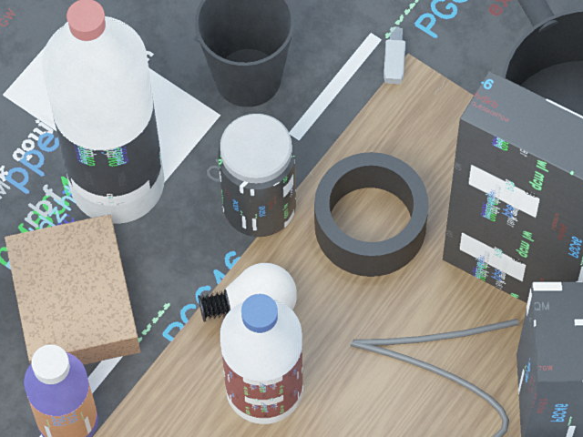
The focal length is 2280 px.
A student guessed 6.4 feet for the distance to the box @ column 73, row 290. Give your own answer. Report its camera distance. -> about 6.6 feet
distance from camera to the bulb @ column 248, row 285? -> about 6.6 feet
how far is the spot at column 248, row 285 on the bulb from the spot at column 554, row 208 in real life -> about 1 foot
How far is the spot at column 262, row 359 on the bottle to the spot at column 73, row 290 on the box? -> about 0.7 feet
